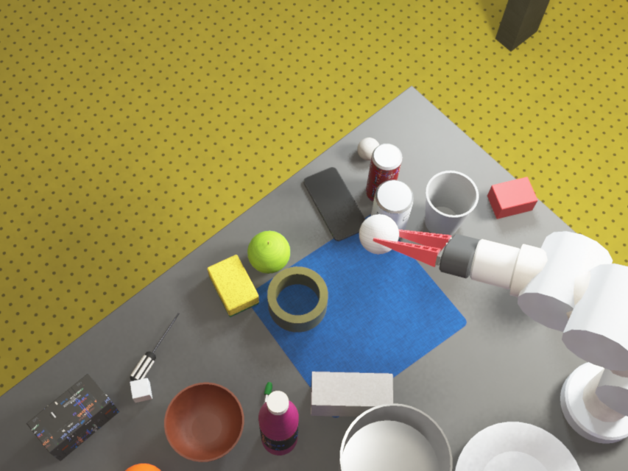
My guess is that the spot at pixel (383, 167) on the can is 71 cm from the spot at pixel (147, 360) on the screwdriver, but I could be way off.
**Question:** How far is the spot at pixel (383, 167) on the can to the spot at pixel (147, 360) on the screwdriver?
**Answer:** Roughly 52 cm.

